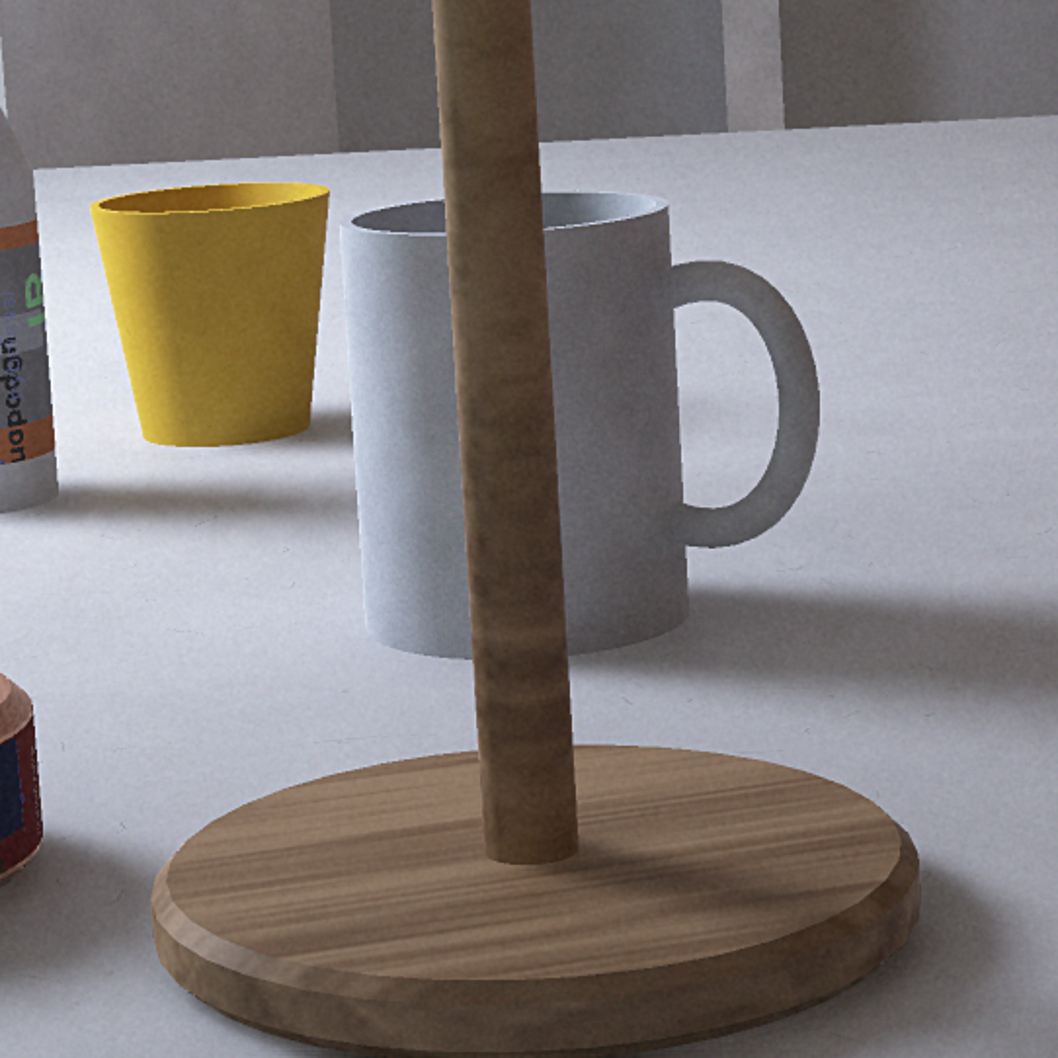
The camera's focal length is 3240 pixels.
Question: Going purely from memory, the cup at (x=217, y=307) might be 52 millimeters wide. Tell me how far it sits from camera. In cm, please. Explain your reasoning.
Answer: True size ≈ 6.7 cm
Edges: (115, 320), (318, 310)
Size in pixels = sqrt((318 - 115)^2 + (320 - 310)^2) = 203 px
Depth = focal length * true size / size in pixels = 3240 * 6.7 / 203 = 106.9 cm
